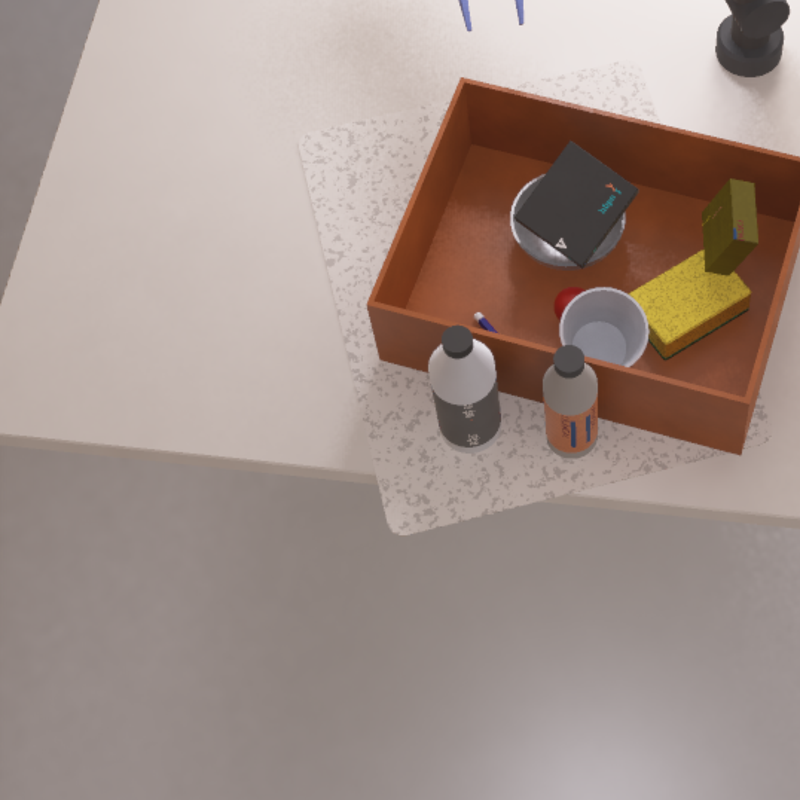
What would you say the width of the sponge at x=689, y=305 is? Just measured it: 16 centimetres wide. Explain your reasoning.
Actual span = 16.0 cm (as stated)
So the width is 16.0 cm.
